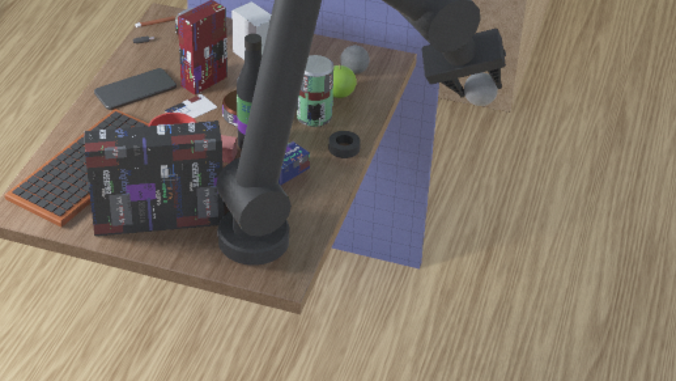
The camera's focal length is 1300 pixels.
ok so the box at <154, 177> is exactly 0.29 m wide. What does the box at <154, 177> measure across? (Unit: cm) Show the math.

Physical size = 29.0 cm, as given
There's nothing to calculate: the width is 29.0 cm.
